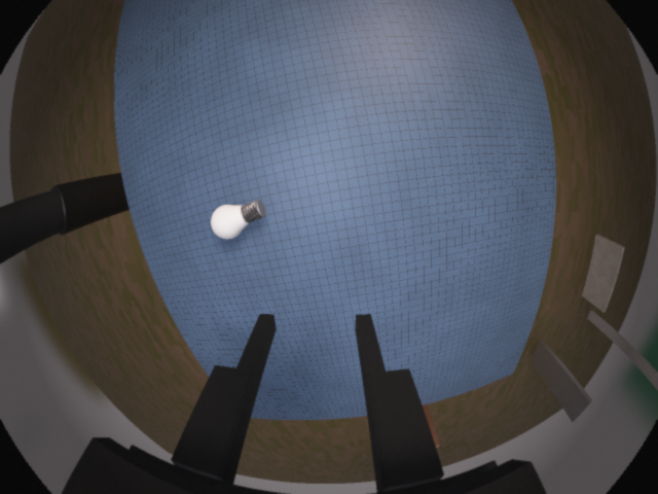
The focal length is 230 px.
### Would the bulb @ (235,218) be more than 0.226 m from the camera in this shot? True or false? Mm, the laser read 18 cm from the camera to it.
False

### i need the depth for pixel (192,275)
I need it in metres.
0.229

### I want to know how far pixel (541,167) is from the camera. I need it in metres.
0.173

